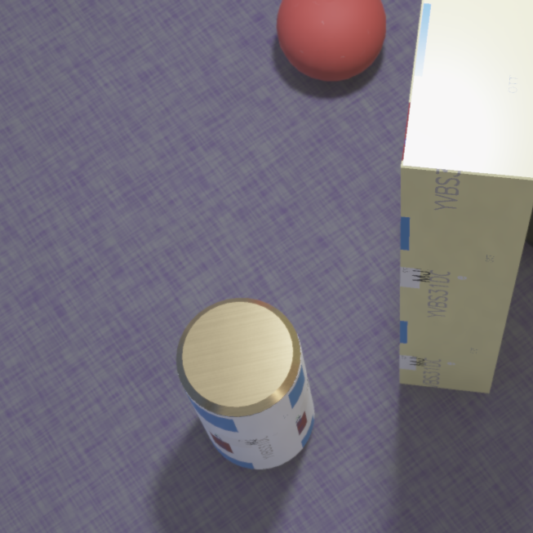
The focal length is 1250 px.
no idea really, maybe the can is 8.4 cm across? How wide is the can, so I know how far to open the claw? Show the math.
Depth ≈ 65.1 cm
Opposite edges: (195, 410), (302, 356)
Apparent size = √((302 - 195)² + (410 - 356)²) = 120 px
Physical size = depth × apparent size / focal length = 65.1 × 120 / 1250 = 6.2 cm
